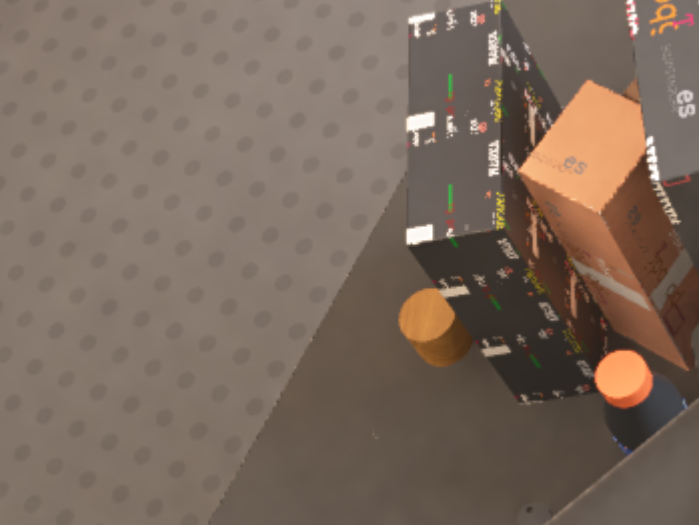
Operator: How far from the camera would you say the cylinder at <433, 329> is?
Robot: 157cm or so.
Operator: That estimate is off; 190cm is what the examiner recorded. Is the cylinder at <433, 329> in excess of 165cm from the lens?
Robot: Yes
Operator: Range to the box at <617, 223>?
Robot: That's 168cm.
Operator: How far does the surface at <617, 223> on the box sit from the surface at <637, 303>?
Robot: I get 12cm.
